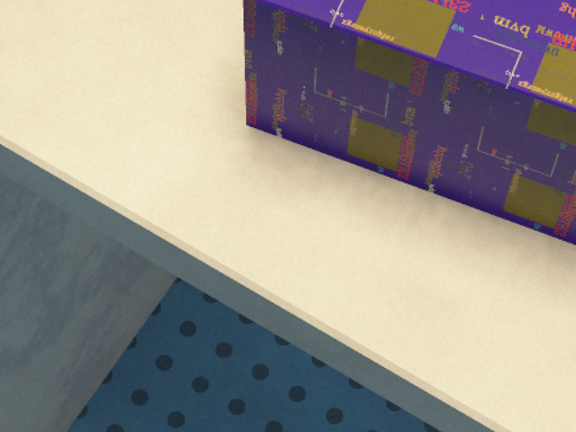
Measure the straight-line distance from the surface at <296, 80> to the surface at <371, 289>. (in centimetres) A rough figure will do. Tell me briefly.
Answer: Roughly 7 cm.
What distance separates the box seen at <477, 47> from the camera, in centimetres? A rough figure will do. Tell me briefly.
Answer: Depth: 48 cm.
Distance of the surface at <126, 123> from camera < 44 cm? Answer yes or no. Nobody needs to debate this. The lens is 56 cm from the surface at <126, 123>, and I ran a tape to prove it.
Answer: No.
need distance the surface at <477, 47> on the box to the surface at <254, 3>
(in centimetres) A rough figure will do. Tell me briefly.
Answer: 7 cm
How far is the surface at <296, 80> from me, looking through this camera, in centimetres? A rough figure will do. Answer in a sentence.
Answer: The camera is 52 cm from the surface at <296, 80>.
